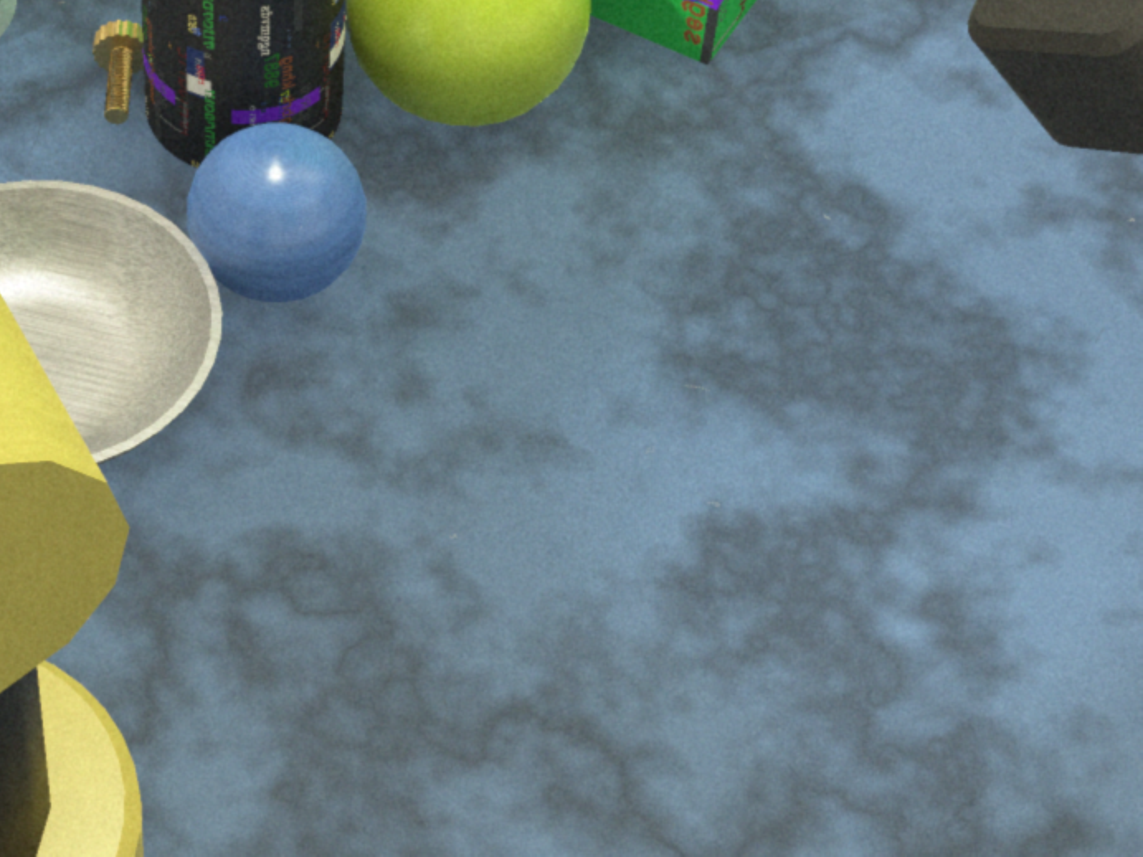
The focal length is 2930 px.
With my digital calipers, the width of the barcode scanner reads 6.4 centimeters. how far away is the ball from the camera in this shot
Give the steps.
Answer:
True span ≈ 5.3 cm
Edge pixels: (187, 212), (365, 212)
Span in pixels = 365 - 187 = 178 px
Distance = focal length · true span / span in pixels = 2930 · 5.3 / 178 = 87.2 cm
